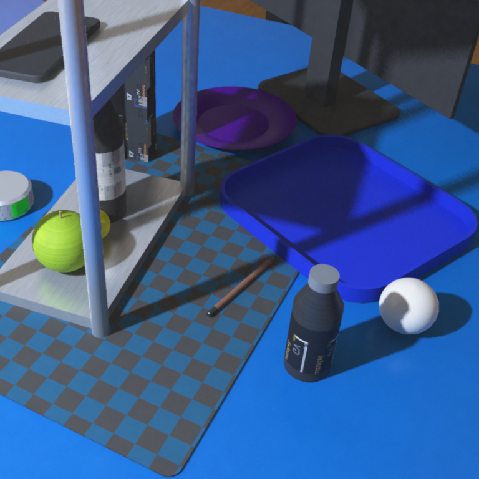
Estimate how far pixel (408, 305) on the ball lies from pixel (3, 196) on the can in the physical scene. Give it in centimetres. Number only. 56
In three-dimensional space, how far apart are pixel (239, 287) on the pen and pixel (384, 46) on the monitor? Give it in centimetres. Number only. 48.3
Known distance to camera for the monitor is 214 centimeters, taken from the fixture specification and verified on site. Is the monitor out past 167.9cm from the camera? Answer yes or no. Yes.
